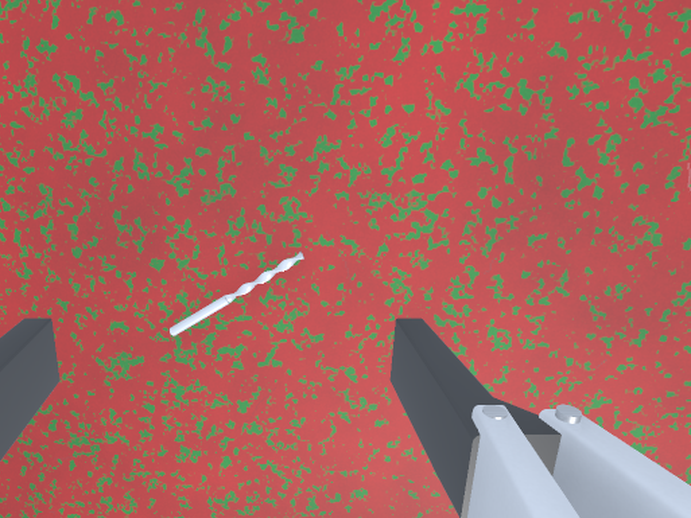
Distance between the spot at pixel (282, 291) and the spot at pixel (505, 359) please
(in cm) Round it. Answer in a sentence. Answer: Measured point to point, the spot at pixel (282, 291) and the spot at pixel (505, 359) are 8 cm apart.
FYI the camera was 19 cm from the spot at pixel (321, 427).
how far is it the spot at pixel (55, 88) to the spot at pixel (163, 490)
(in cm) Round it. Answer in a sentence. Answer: The distance from the spot at pixel (55, 88) to the spot at pixel (163, 490) is 16 cm.
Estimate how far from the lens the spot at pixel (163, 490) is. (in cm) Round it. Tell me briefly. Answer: The depth of the spot at pixel (163, 490) is 20 cm.
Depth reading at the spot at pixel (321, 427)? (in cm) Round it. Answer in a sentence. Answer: Measured from the camera, the spot at pixel (321, 427) is 19 cm away.
